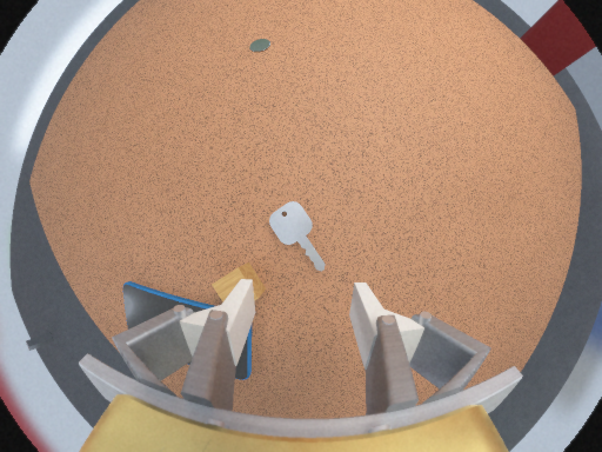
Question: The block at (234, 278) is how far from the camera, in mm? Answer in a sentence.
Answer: In camera coordinates, the block at (234, 278) has a depth of 139 mm.

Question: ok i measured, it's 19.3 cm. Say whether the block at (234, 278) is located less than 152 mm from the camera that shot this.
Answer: no

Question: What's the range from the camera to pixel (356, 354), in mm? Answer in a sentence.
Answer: Relative to the camera, pixel (356, 354) sits at a depth of 219 mm.

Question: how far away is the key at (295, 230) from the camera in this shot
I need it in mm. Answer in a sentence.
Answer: Along the camera's viewing axis, the key at (295, 230) is 220 mm out.

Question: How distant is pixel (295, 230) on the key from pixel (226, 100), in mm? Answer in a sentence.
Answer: Measured in 3D, the distance from pixel (295, 230) on the key to pixel (226, 100) is 189 mm.

